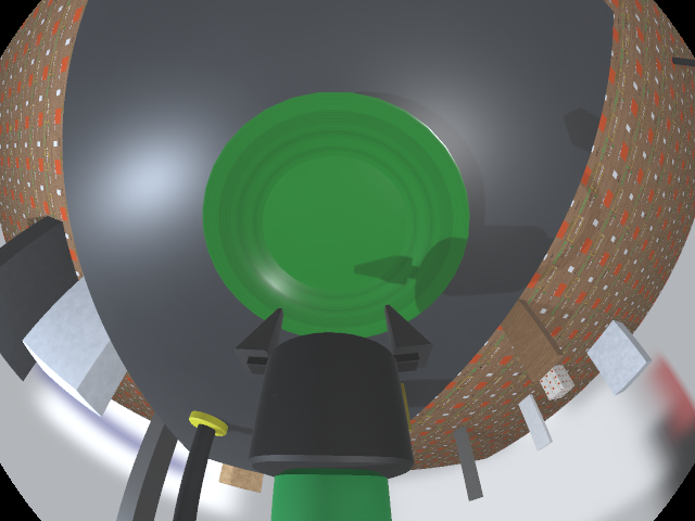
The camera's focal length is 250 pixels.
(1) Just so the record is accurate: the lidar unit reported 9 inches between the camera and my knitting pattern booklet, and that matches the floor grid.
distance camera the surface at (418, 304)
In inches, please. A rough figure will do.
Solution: 8 inches.
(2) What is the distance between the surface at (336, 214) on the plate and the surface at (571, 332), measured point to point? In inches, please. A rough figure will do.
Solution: 98 inches.
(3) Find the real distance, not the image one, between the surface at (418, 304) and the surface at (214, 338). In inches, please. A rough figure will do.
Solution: 9 inches.
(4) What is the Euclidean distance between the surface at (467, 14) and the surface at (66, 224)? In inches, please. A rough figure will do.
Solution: 92 inches.
